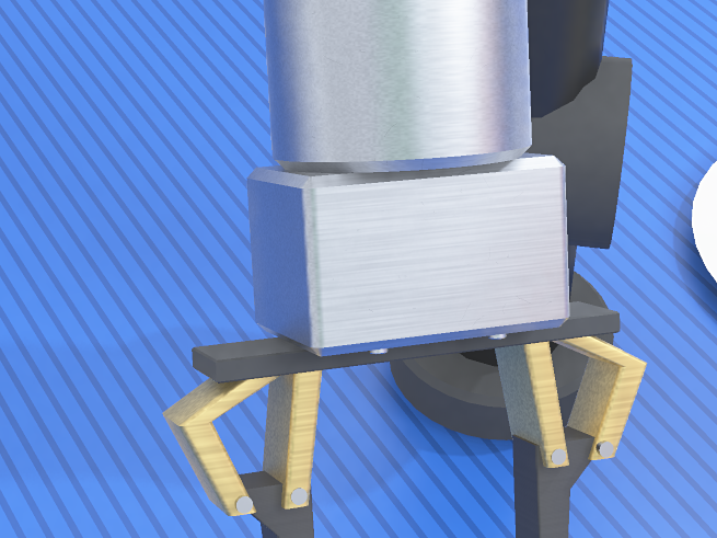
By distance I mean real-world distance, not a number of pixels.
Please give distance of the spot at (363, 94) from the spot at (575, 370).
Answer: About 0.514m.
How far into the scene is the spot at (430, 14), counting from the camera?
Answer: About 0.39m.
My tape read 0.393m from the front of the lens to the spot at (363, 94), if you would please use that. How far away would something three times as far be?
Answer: 1.179m.
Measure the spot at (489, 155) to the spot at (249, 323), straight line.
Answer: About 0.568m.
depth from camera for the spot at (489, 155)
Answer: About 0.402m.
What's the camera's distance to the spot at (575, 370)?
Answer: About 0.884m.
